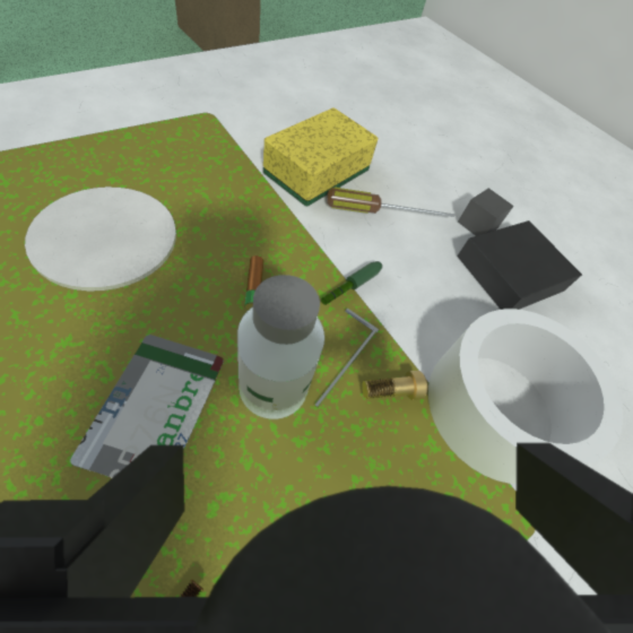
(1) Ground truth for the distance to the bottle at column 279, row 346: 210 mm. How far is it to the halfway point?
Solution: 105 mm
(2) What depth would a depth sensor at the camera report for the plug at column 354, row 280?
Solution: Approximately 347 mm
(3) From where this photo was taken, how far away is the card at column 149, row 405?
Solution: Approximately 273 mm
